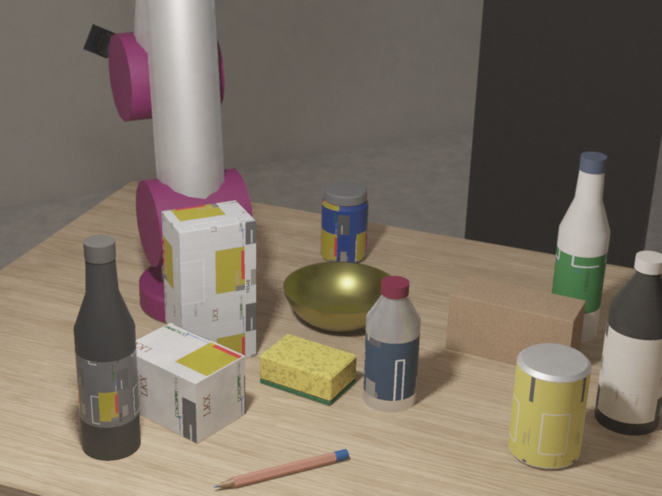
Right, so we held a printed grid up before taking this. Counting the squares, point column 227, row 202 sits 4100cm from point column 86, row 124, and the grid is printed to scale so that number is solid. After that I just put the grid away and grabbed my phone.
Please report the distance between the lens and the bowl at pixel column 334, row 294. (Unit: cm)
approximately 153.4cm

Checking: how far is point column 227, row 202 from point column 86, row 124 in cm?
I think there's been a mix-up: it looks like 272.4cm, not 4100cm.

